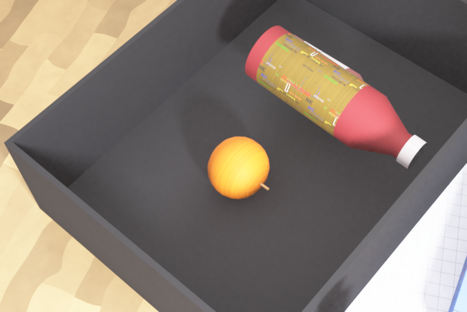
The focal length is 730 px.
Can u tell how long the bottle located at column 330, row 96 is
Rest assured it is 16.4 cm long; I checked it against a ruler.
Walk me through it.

Real size ≈ 16.4 cm (from the question)
Answer: 16.4 cm
